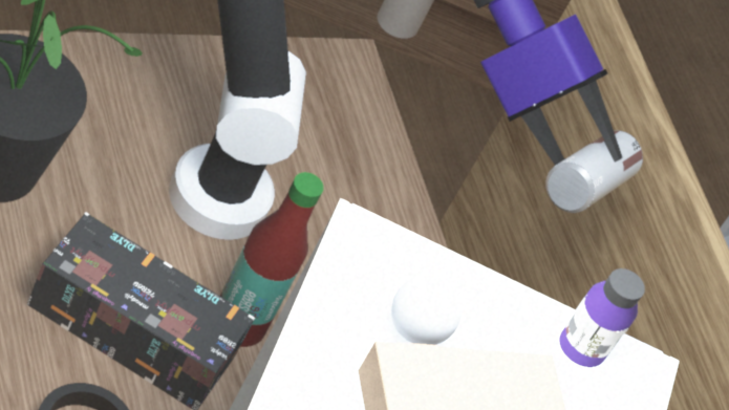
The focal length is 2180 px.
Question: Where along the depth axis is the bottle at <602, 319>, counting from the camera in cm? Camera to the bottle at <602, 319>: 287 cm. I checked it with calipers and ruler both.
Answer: 287

